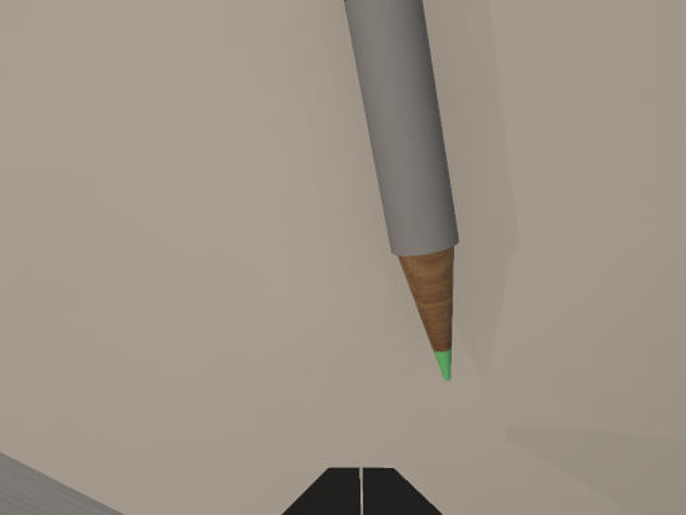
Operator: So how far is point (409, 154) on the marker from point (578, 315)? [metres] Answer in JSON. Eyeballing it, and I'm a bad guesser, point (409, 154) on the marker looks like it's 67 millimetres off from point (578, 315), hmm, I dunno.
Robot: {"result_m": 0.074}
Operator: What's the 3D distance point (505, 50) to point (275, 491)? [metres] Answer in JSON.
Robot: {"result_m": 0.15}
